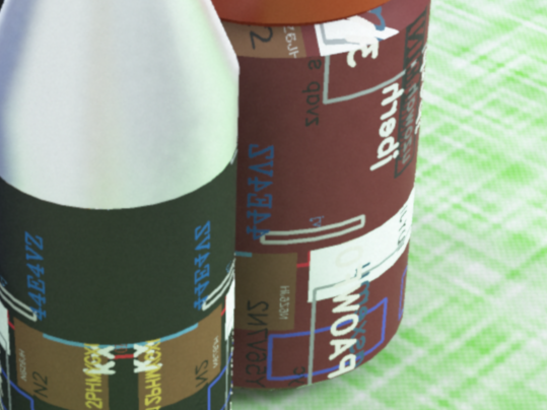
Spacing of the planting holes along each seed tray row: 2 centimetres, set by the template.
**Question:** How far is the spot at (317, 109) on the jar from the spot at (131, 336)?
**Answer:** 7.1 centimetres

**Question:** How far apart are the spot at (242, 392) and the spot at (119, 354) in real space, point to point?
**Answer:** 9 centimetres

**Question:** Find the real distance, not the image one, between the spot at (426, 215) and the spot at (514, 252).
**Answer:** 2.9 centimetres

